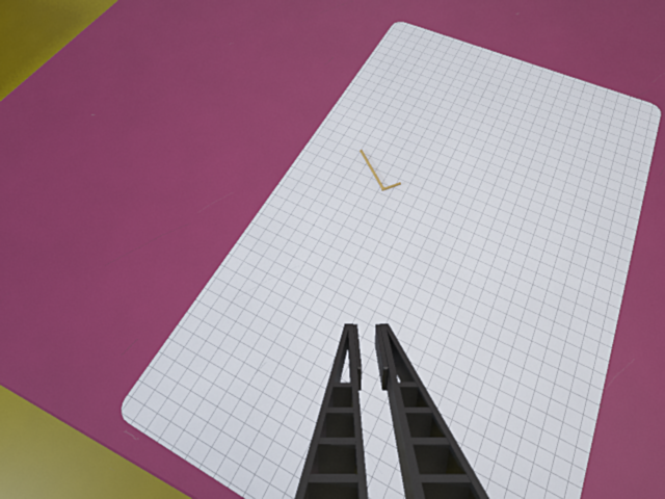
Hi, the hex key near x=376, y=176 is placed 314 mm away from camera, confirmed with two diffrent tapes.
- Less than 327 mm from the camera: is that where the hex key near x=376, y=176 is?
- Yep
